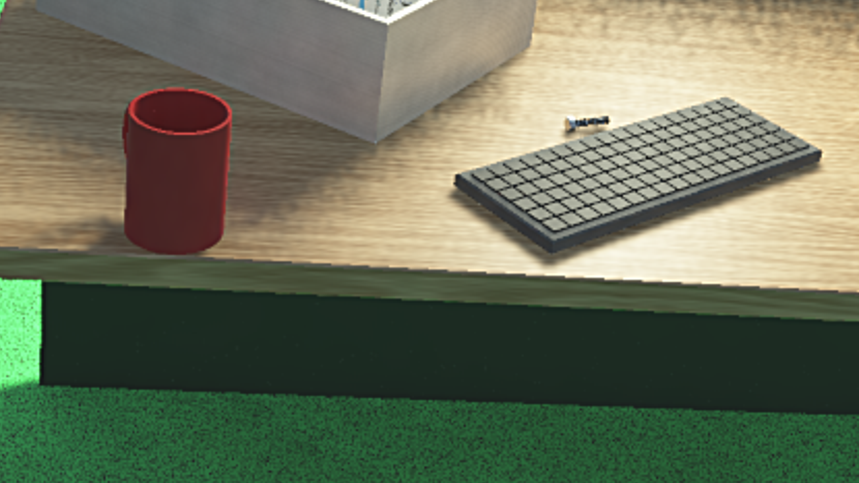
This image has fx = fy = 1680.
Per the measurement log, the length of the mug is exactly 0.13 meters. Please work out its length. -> 0.13 meters
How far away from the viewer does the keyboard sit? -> 1.52 meters
